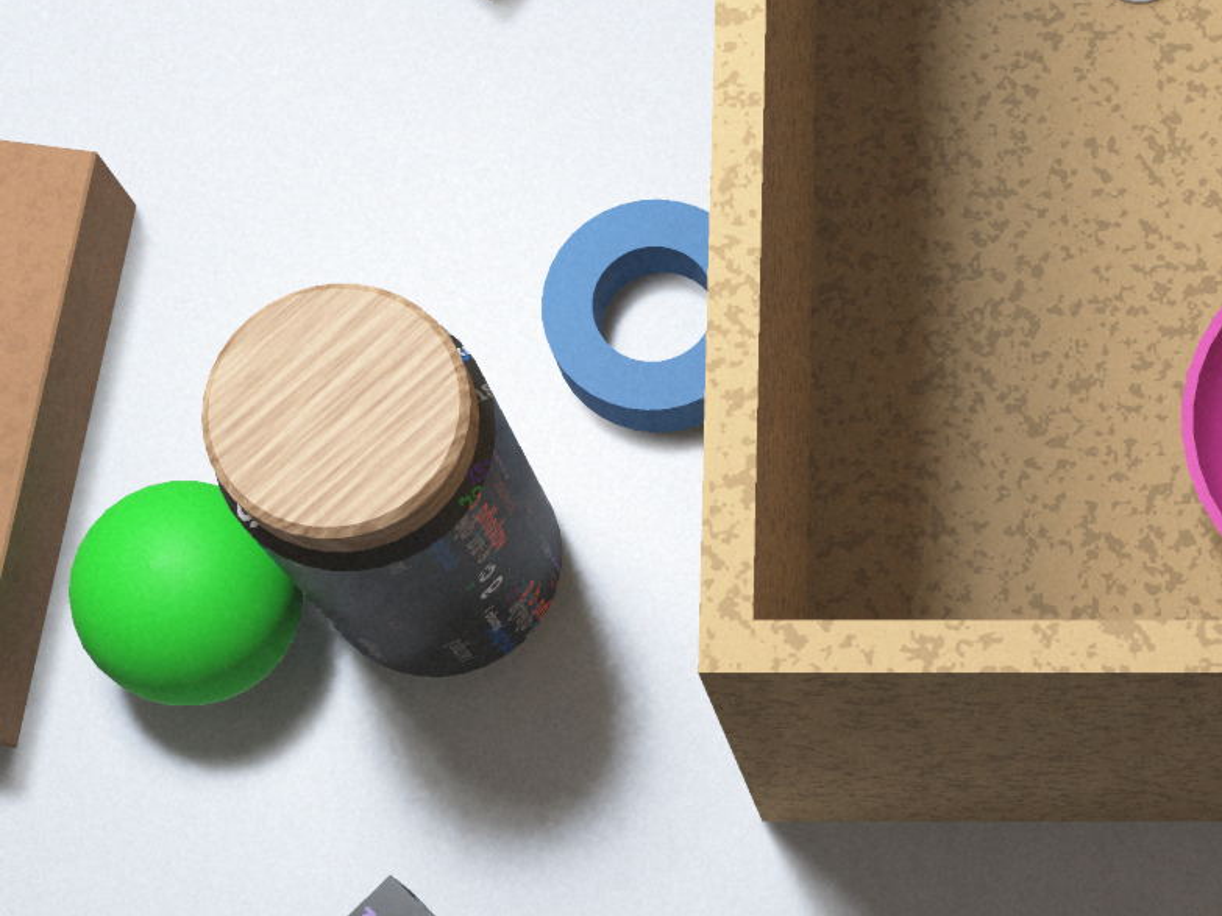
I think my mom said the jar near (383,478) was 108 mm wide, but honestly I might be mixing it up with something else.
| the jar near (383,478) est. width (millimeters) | 61 |
